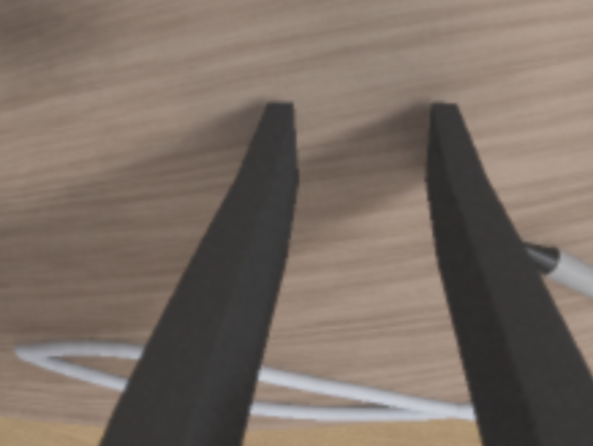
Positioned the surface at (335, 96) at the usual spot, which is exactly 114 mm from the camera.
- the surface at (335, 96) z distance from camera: 114 mm
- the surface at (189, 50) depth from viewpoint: 111 mm
